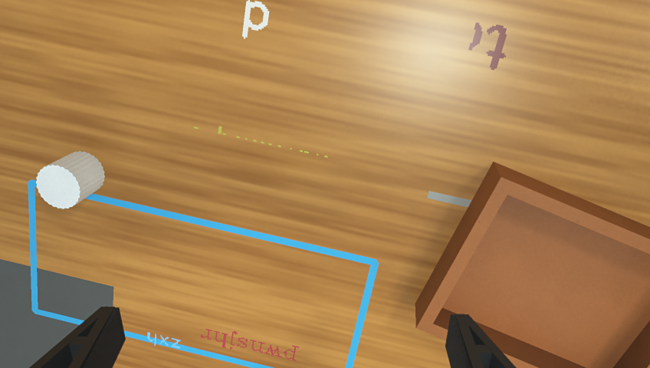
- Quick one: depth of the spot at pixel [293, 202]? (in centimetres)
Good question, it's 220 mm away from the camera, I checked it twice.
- 22 centimetres.
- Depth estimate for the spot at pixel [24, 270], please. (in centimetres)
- 25.2 centimetres.
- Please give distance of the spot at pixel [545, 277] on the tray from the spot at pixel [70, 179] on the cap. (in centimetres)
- 19.4 centimetres.
